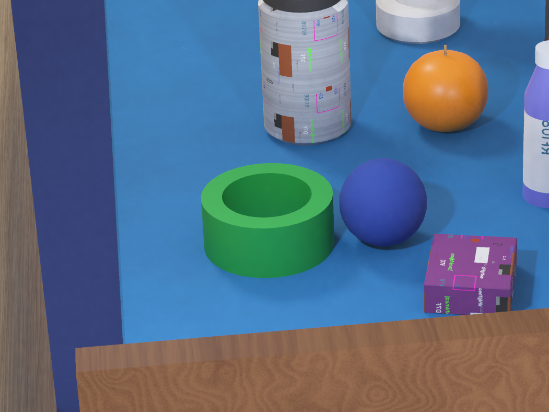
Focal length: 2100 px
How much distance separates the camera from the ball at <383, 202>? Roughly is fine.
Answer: 6 feet
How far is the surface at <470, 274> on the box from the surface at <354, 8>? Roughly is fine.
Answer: 2 feet
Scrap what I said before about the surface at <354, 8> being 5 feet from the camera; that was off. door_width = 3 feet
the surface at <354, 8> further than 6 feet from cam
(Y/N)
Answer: Y
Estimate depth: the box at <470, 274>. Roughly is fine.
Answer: 6 feet
